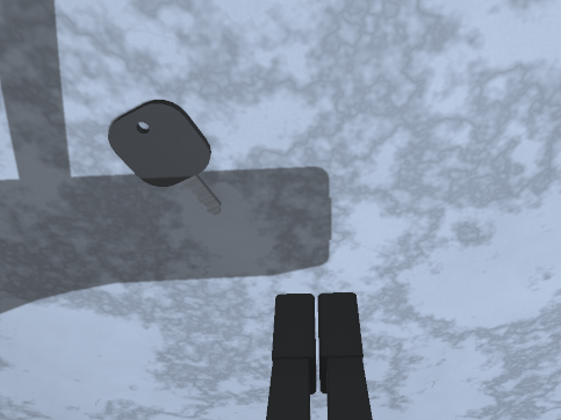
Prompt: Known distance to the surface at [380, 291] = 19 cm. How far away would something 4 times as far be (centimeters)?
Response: It works out to 76 cm.

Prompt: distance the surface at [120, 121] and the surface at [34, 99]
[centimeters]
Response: 2.5 cm

